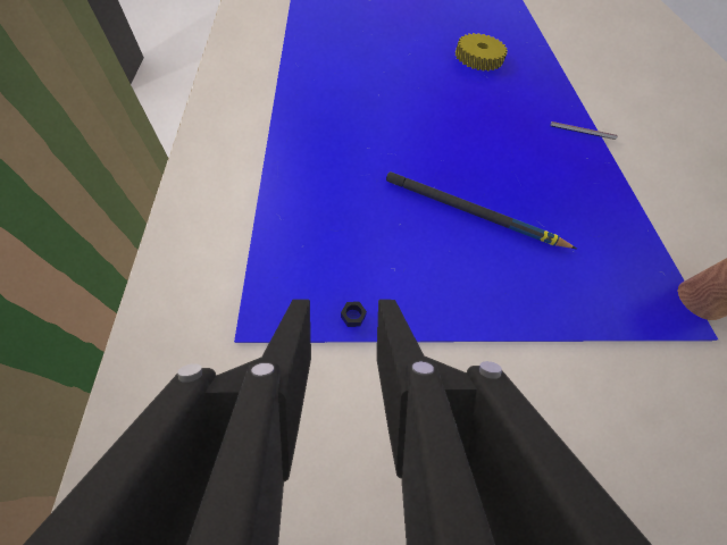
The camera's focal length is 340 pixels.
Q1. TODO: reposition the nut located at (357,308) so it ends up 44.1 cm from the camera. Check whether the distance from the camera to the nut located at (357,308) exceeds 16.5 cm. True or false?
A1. true

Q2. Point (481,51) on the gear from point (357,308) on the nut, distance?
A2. 30.8 cm

